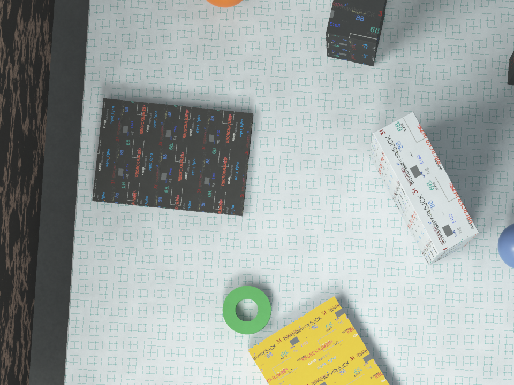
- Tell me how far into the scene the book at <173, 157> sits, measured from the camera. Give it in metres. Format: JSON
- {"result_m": 3.1}
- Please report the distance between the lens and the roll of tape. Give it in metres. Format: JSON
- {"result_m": 3.08}
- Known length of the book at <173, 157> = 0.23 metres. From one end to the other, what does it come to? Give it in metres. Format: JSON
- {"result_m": 0.23}
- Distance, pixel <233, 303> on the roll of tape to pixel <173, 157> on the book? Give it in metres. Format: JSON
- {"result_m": 0.24}
